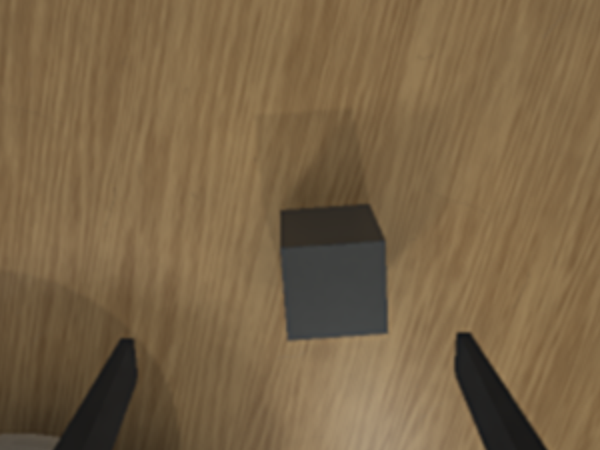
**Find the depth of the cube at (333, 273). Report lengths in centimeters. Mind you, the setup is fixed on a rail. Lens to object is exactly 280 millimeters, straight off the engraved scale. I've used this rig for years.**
The stated value is 28 centimetres.

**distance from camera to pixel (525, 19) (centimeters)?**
It's 28.5 centimetres away.

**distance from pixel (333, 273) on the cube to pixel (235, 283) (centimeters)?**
Straight line: 7.7 centimetres.

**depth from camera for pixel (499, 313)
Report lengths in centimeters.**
Depth: 34.9 centimetres.

